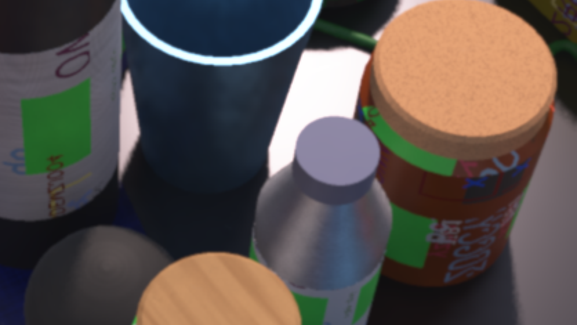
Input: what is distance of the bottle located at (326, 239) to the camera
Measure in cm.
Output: 60.3
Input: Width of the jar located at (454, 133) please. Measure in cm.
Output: 7.4
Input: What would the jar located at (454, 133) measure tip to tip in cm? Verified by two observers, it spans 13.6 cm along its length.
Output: 13.6
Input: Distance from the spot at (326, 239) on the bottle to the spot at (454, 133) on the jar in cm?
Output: 7.5
